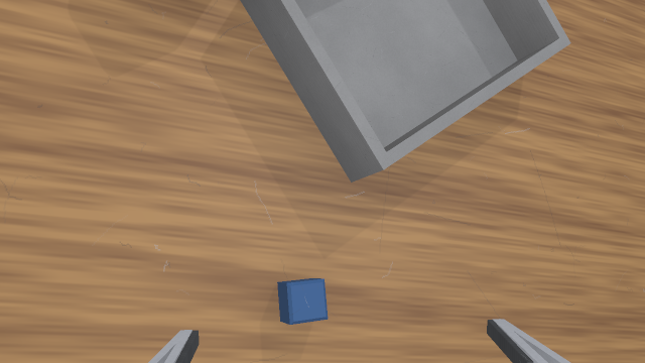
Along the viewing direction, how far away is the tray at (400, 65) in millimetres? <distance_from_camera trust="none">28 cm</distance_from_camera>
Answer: I'd estimate 262 millimetres.
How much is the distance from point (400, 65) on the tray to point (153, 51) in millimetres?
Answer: I get 125 millimetres.
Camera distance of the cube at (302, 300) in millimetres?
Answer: Looks like 208 millimetres.
